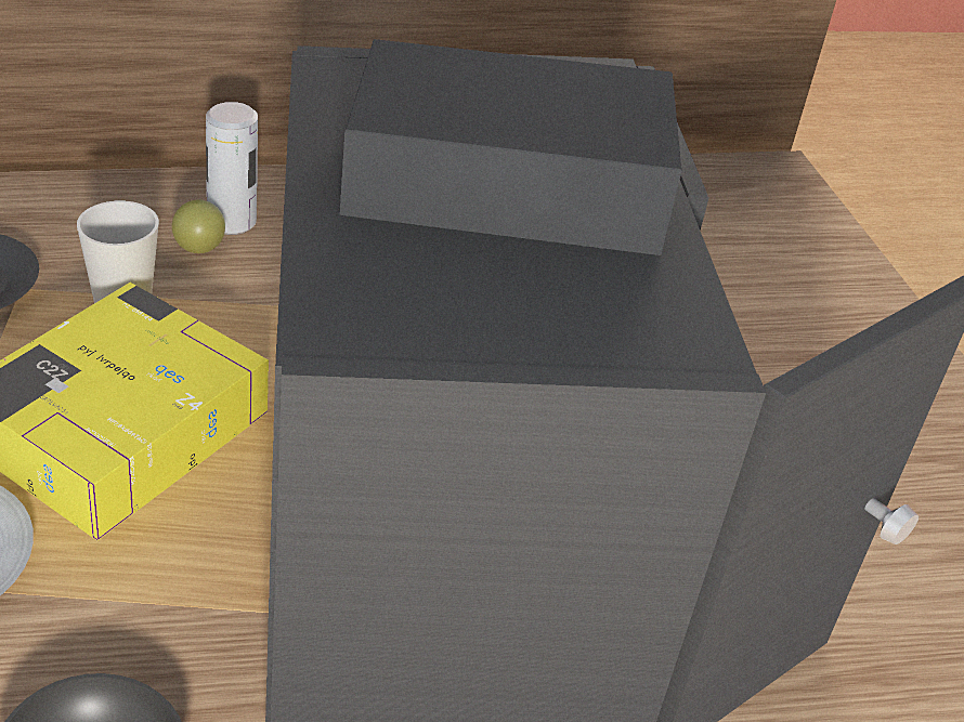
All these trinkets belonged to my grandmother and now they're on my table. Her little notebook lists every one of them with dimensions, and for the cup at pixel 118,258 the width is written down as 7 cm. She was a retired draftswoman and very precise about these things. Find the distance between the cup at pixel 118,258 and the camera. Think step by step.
True span = 7.0 cm (as stated)
Edge pixels: (83, 255), (157, 242)
Apparent span = √((157 - 83)² + (255 - 242)²) = 75 px
Focal length ≈ 1310 px
Depth = focal length · true span / apparent span = 1310 · 7.0 / 75 = 122.3 cm
